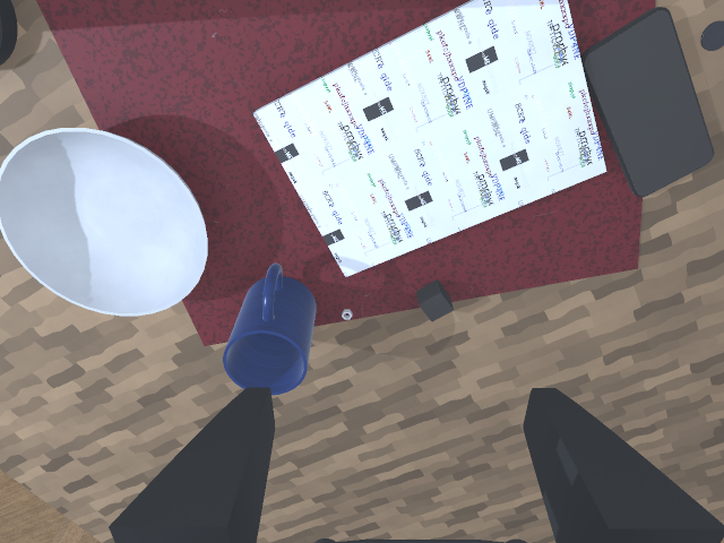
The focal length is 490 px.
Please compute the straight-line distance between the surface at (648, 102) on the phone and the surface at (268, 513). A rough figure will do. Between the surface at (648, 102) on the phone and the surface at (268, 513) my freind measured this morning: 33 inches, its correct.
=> I'll go with the given 33 inches.
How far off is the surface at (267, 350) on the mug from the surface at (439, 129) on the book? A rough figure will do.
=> It comes to 13 inches.
